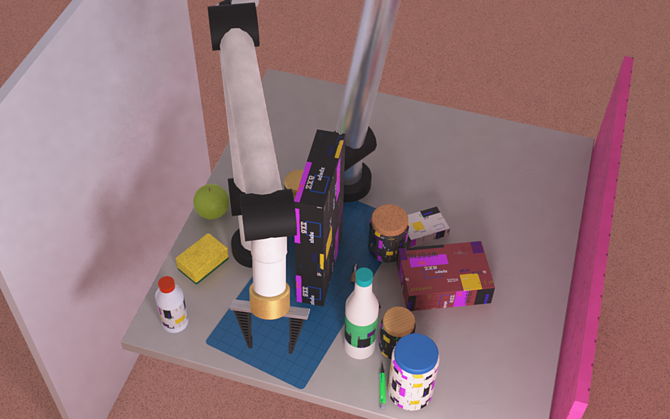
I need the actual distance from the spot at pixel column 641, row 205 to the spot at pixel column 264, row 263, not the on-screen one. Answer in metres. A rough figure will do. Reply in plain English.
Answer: About 1.7 metres, straight-line.
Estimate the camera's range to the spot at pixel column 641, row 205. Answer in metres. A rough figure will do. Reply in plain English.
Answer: I'd estimate 2.8 metres.
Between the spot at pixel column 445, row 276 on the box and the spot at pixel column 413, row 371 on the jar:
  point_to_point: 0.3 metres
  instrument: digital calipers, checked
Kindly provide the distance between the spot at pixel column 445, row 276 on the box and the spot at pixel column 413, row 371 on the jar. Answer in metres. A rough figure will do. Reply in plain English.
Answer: Straight line: 0.3 metres.
